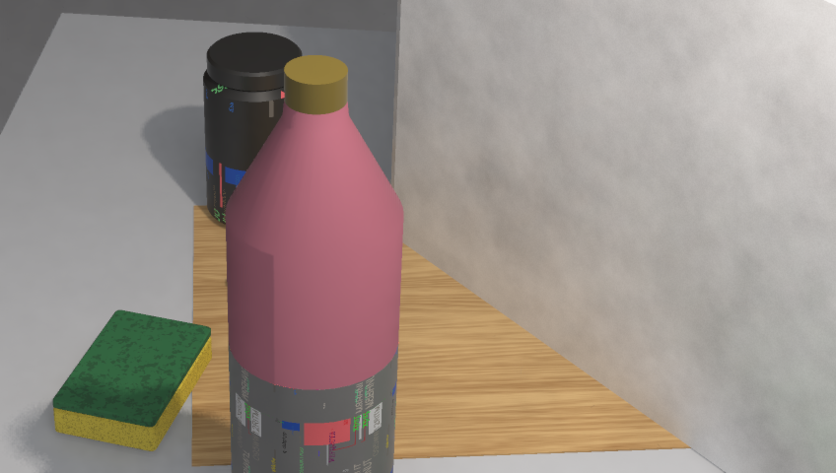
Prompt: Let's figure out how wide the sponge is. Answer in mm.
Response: ~72 mm

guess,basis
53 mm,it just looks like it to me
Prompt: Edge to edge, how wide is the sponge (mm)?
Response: ~72 mm

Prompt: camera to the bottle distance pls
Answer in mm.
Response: ~837 mm

